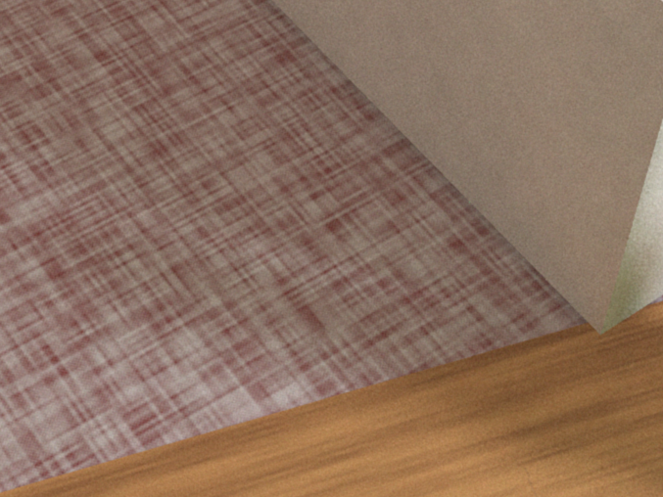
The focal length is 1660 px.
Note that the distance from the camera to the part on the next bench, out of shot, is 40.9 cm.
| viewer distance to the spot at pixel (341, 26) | 70.5 cm |
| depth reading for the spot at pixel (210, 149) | 69.7 cm |
